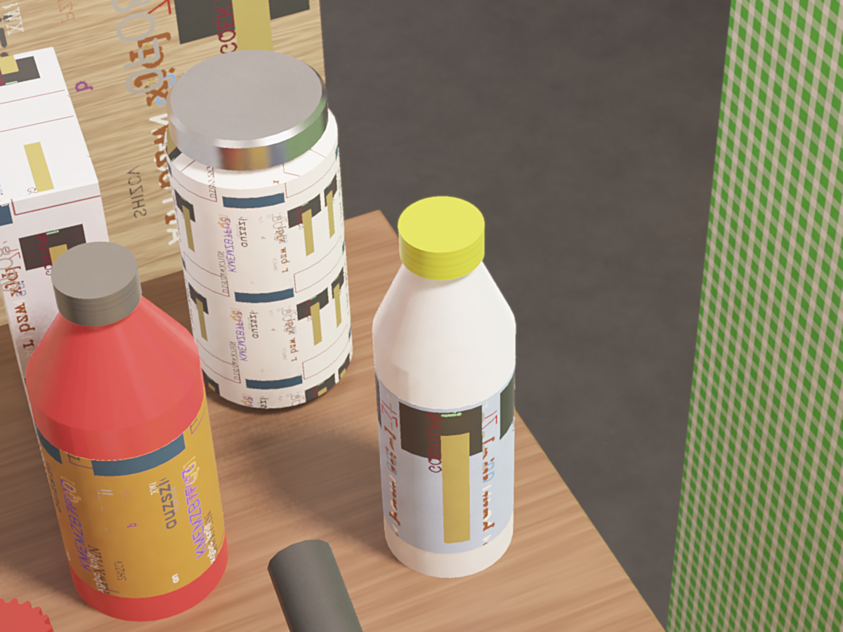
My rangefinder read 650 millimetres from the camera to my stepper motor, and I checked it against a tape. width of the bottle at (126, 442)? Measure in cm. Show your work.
Distance from the camera ~ 69.5 cm
Edge pixels: (41, 450), (207, 411)
Apparent size = sqrt((207 - 41)**2 + (450 - 411)**2) = 171 px
Focal length ~ 1890 px
Physical size = distance from the camera * apparent size / focal length = 69.5 * 171 / 1890 = 6.3 cm
